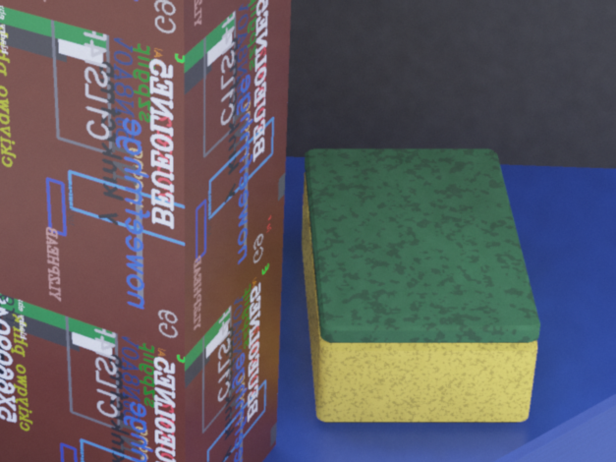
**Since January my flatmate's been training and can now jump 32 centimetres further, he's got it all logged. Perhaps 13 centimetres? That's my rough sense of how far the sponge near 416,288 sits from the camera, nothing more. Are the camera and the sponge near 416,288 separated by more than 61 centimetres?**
No

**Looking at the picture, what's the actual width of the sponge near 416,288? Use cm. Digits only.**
7

